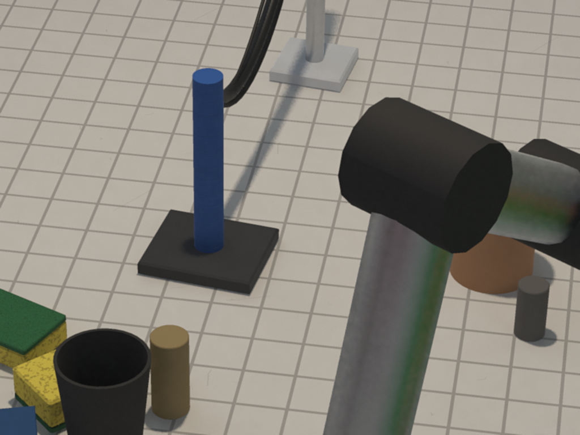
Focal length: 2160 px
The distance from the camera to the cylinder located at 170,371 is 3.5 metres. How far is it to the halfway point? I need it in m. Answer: That comes to 1.75 metres.
